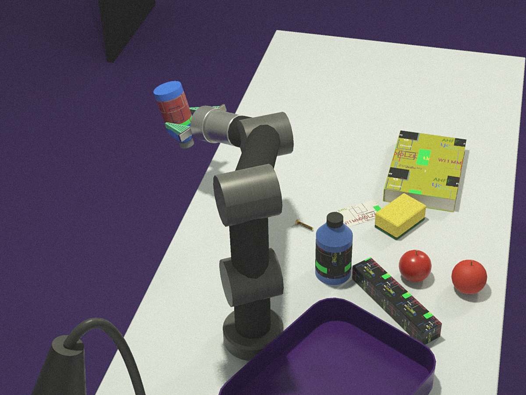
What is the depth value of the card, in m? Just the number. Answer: 1.87
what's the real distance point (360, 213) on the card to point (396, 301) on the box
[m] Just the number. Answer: 0.28
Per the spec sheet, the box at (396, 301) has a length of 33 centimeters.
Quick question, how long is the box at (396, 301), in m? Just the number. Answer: 0.33
